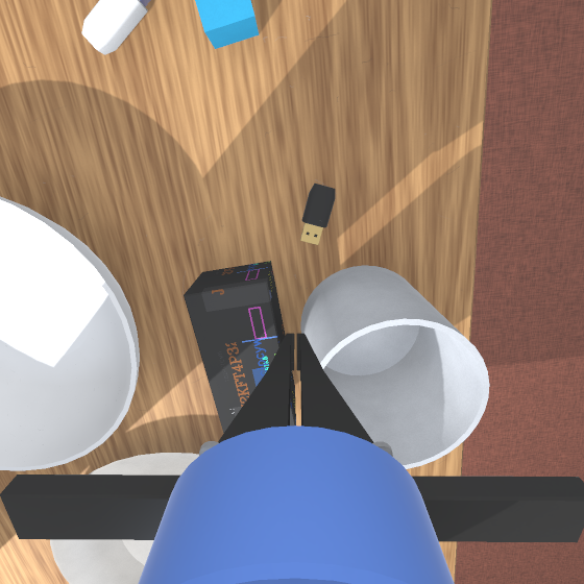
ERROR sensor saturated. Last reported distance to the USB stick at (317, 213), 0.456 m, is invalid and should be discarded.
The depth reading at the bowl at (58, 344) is 0.25 m.
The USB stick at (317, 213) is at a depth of 0.215 m.
